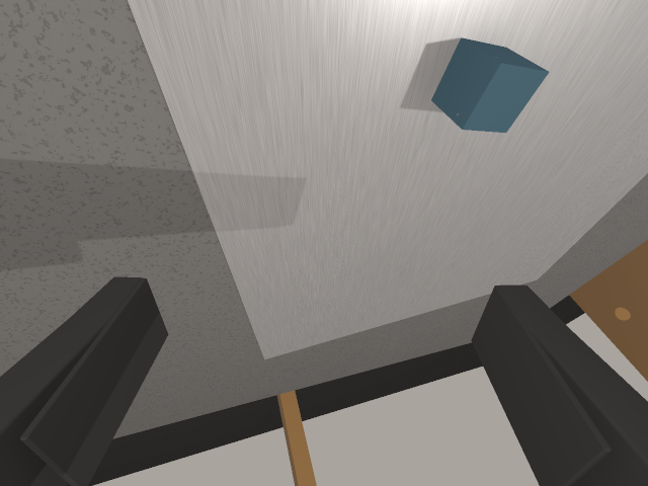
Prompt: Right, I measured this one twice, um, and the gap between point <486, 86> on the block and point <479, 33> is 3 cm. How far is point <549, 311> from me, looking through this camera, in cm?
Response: 10.3 cm

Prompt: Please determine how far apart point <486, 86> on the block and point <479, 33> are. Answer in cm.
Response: 3 cm

